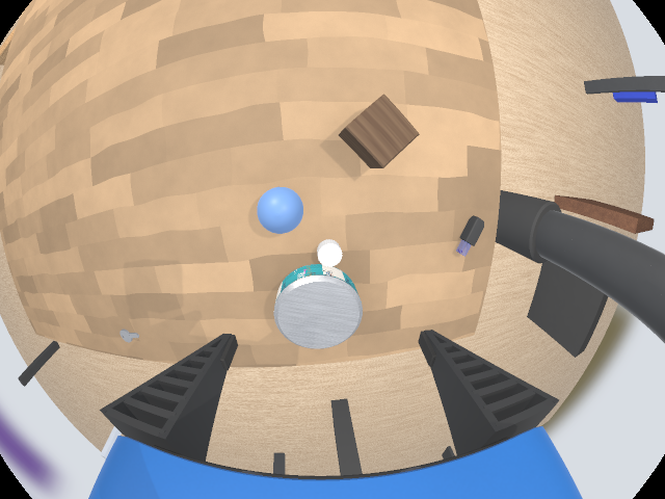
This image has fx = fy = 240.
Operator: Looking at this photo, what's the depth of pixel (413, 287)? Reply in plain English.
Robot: The distance from the camera to pixel (413, 287) is 26.2 centimetres.
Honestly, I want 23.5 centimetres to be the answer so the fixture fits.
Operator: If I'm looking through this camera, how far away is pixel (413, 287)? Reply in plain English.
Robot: Along the camera's viewing axis, pixel (413, 287) is 26.2 centimetres out.
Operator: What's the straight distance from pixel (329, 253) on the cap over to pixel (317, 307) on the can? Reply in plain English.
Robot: A string stretched from pixel (329, 253) on the cap to pixel (317, 307) on the can would measure 5.1 centimetres.
